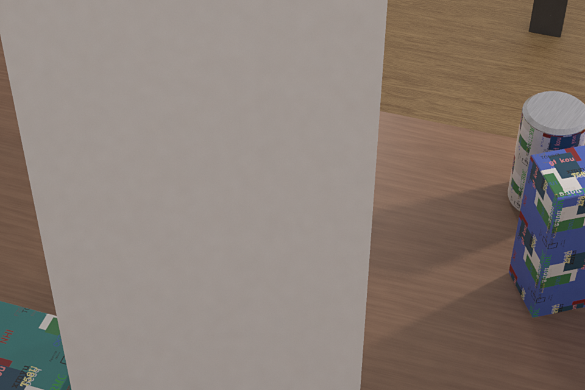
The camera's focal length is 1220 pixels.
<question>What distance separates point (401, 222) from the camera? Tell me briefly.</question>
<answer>The depth at point (401, 222) is 1255 mm.</answer>
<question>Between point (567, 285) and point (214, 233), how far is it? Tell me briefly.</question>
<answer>Going straight from point (214, 233) to point (567, 285) covers 519 mm.</answer>
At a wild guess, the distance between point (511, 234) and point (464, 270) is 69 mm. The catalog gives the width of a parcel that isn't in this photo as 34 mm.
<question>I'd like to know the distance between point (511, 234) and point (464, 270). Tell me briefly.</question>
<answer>From point (511, 234) to point (464, 270) it is 73 mm.</answer>
